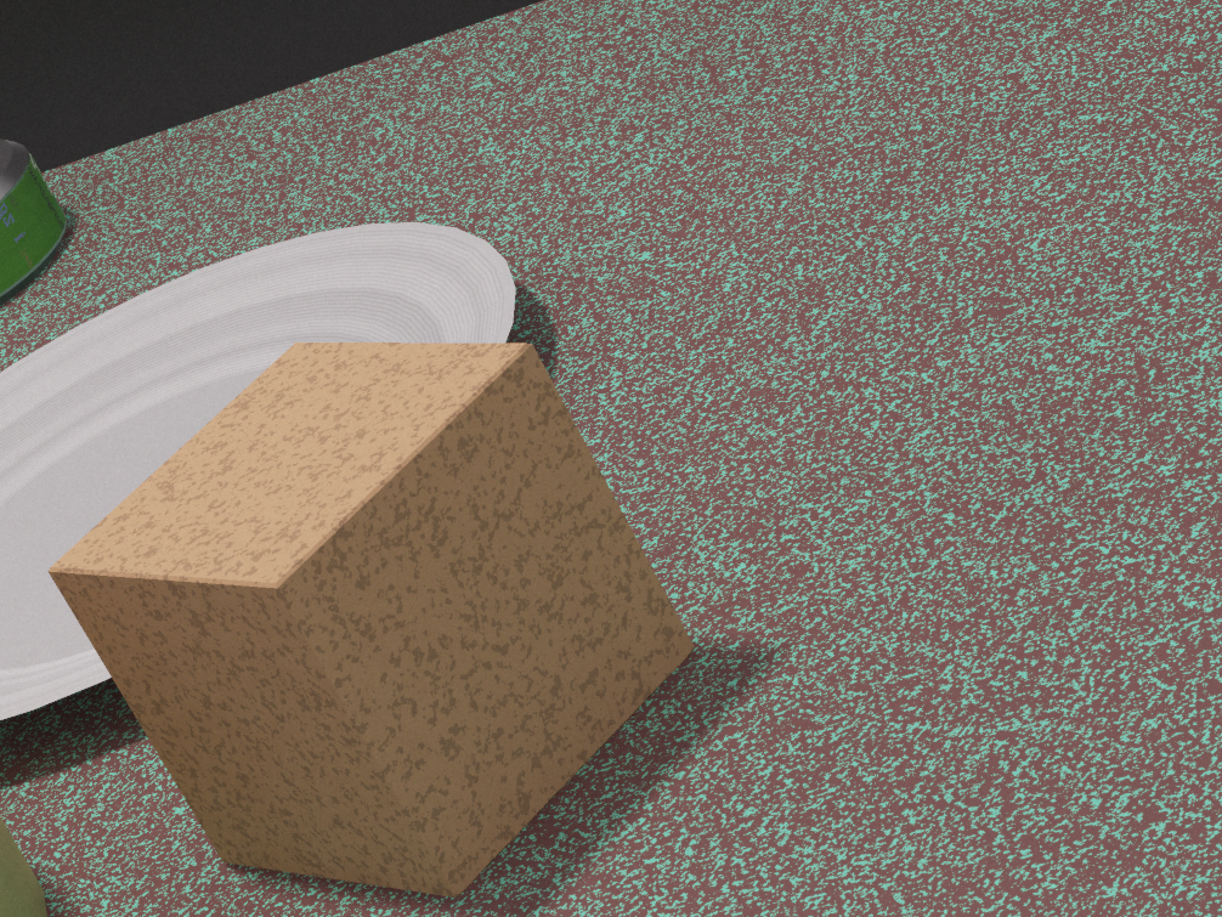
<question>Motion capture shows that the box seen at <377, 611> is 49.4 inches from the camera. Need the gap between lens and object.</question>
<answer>49.4 inches</answer>
